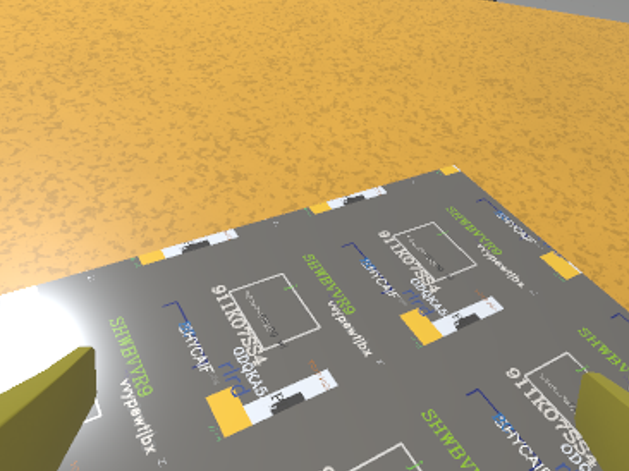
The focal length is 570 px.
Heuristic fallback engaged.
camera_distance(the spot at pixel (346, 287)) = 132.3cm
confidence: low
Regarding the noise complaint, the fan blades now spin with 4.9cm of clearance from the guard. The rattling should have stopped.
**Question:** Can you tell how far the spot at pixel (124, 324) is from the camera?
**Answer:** Measured from the camera, the spot at pixel (124, 324) is 14cm away.

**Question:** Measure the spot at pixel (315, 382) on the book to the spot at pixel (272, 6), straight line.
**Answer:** The 3D distance between the spot at pixel (315, 382) on the book and the spot at pixel (272, 6) comes to 27.3cm.

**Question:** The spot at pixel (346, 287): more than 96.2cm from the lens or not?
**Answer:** No.

